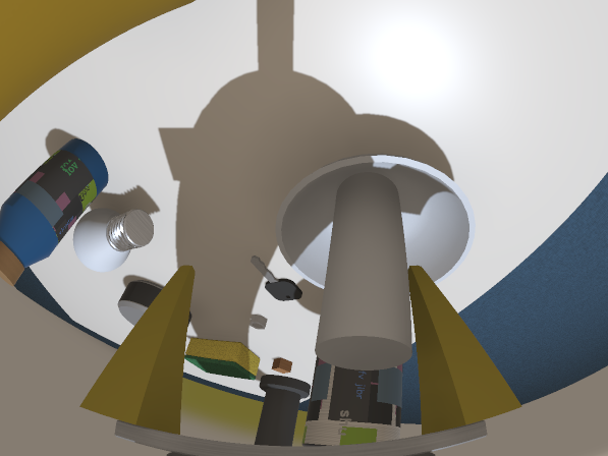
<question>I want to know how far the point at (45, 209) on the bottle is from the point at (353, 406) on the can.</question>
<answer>8.6 in</answer>
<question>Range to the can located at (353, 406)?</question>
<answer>5.8 in</answer>
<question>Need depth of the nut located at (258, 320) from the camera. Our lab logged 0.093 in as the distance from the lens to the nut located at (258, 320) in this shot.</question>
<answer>It looks closer to 10.6 in, so I'd double-check that 0.093 in.</answer>
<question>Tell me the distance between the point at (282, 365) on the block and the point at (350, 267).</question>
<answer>12.1 in</answer>
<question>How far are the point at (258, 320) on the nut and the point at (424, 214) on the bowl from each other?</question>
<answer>7.5 in</answer>
